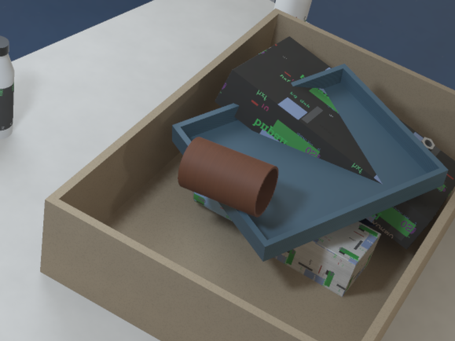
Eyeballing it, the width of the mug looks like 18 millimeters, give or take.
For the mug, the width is 63 millimeters.
